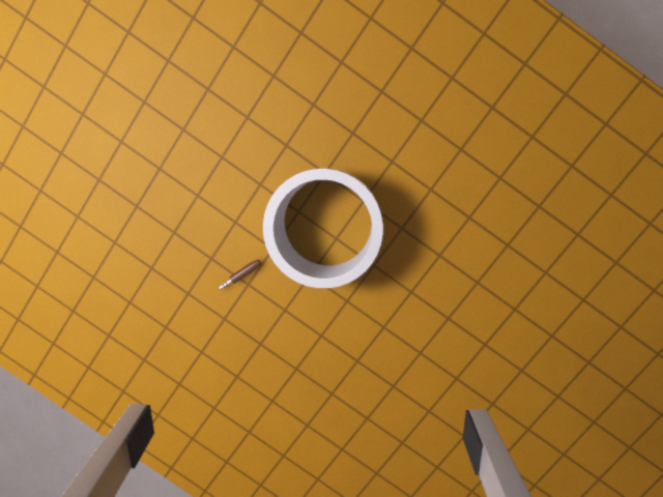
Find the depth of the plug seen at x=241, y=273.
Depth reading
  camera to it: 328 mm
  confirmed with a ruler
328 mm
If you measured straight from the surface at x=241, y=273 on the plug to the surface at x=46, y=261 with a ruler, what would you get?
157 mm
